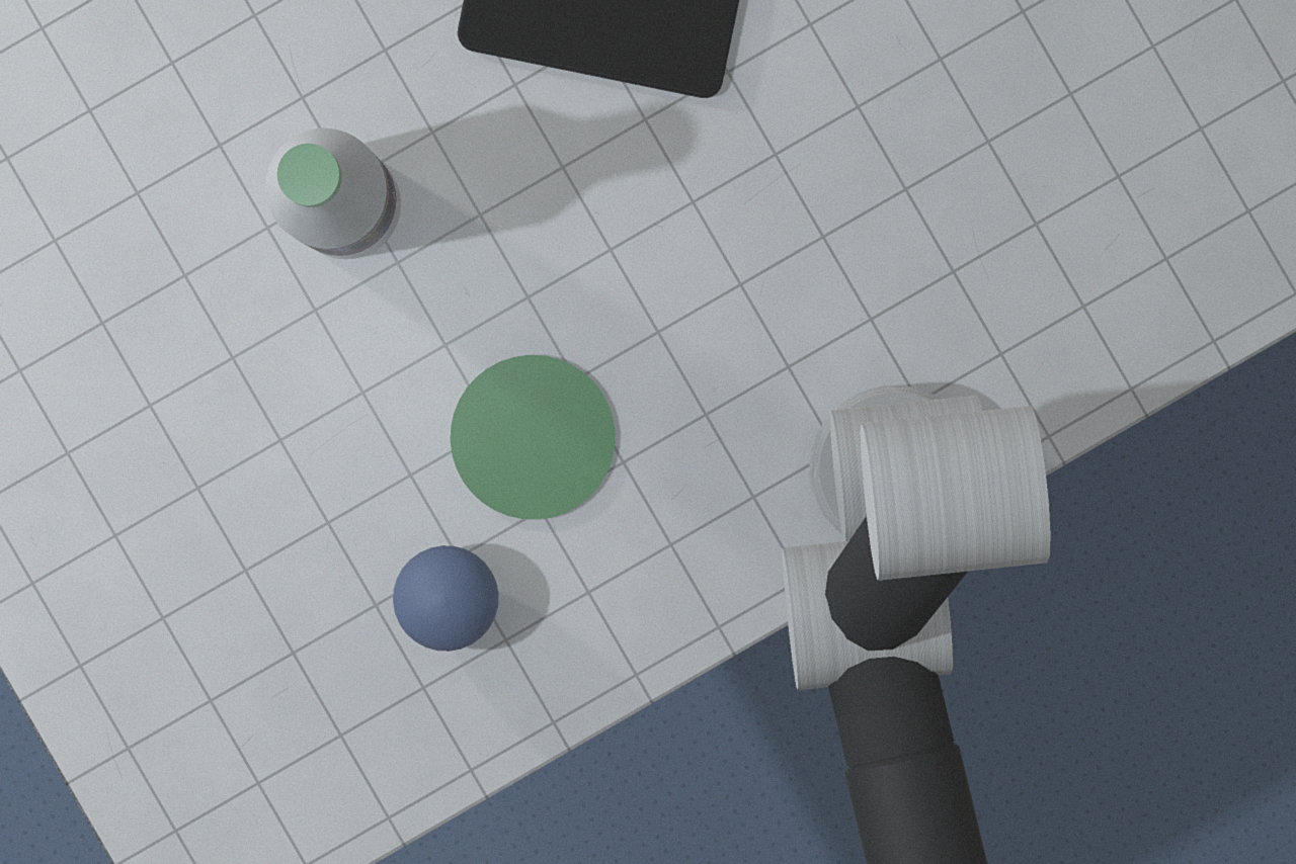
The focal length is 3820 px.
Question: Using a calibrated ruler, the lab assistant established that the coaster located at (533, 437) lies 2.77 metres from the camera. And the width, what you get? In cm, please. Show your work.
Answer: Depth ≈ 277.0 cm (from the question)
Opposite edges: (451, 437), (614, 437)
Span in pixels = 614 - 451 = 163 px
True span = depth × span in pixels / focal length = 277.0 × 163 / 3820 = 11.8 cm
